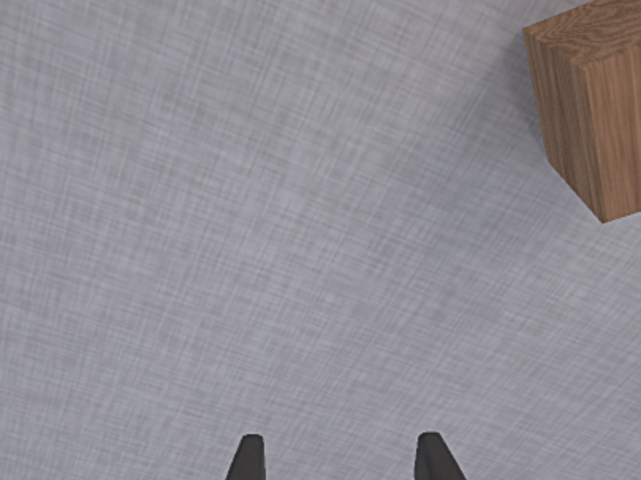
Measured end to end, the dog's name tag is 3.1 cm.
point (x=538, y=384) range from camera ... 24.3 cm
